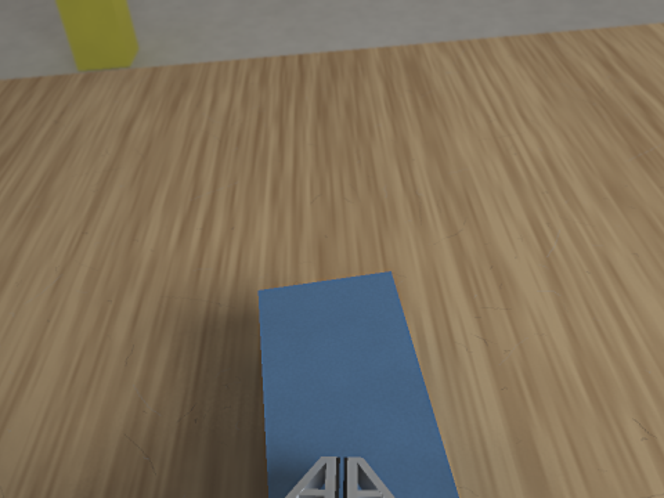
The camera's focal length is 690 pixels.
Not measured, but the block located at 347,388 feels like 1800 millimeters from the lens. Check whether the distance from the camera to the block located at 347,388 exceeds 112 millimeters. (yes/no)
Yes

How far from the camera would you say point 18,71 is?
2361 millimeters

